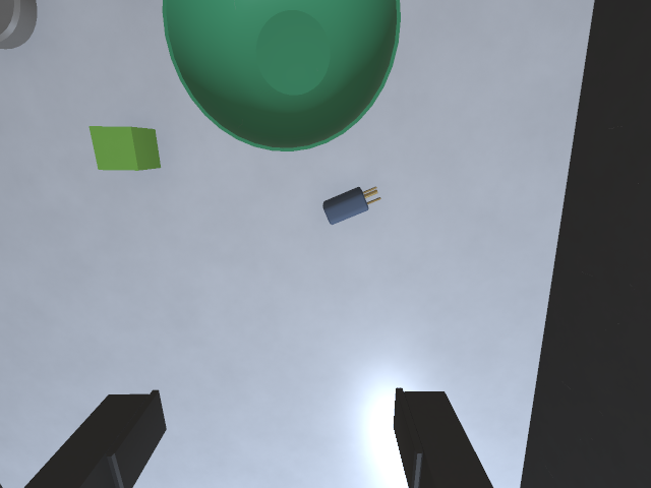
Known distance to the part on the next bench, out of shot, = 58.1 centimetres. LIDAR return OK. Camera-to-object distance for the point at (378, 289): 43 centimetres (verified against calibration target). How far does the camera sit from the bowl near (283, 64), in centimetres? 34.2 cm.
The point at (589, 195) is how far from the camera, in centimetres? 63.3 cm.
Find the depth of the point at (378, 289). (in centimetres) 43 cm.
